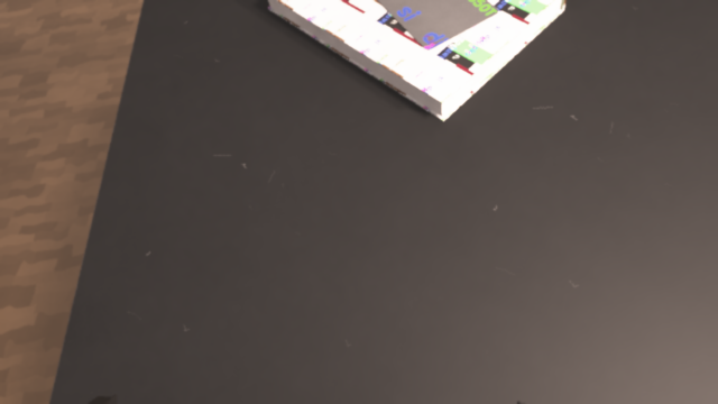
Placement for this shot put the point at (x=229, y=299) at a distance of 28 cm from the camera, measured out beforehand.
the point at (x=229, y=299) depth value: 28 cm.
